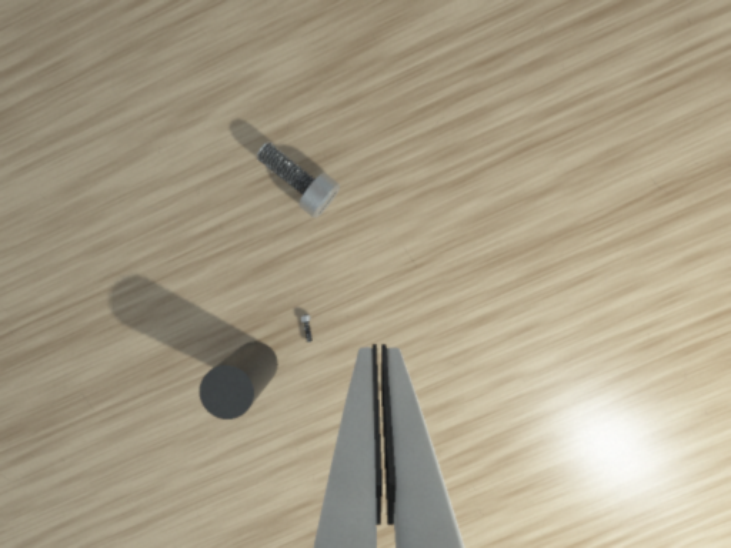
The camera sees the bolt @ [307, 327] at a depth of 33.8 cm.
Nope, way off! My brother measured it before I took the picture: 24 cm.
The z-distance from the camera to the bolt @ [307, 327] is 24 cm.
